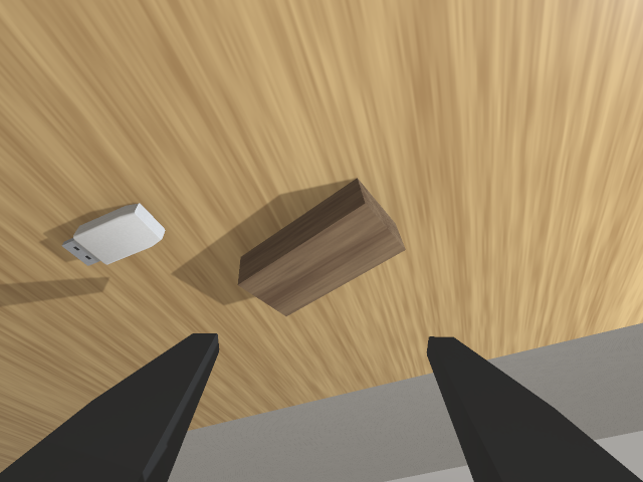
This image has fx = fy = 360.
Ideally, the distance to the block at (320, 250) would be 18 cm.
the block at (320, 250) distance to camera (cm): 15.1
